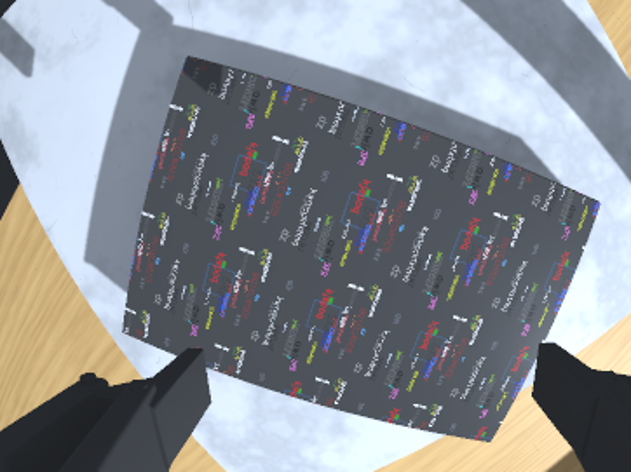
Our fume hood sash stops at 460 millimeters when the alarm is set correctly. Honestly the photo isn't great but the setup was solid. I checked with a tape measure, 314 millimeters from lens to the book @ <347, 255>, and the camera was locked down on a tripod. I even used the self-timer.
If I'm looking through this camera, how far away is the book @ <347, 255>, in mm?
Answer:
314 millimeters
